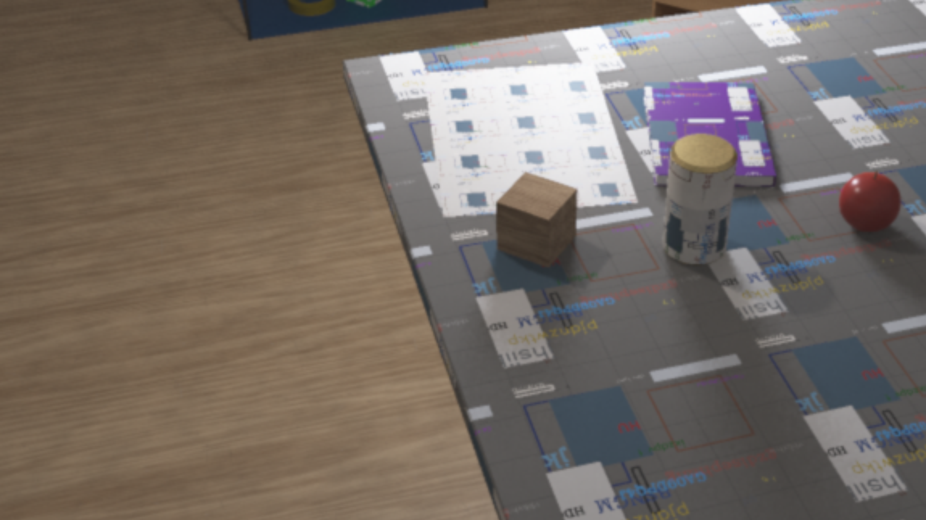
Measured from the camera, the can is 1.28 meters away.
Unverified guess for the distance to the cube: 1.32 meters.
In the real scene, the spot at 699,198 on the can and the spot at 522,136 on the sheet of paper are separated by 0.31 meters, point to point.
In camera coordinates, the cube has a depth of 1.3 meters.
